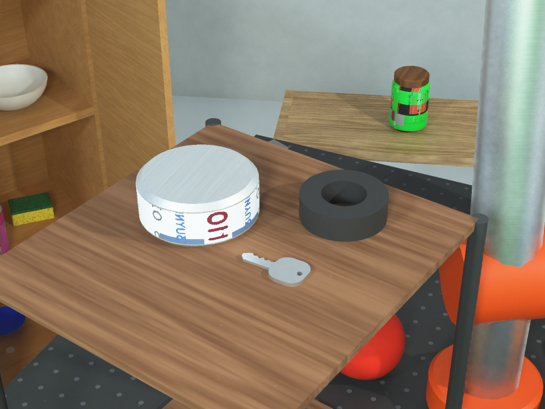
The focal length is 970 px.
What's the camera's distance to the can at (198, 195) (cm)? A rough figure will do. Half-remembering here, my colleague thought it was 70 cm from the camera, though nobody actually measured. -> 64
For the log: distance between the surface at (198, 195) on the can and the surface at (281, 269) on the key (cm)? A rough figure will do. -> 7
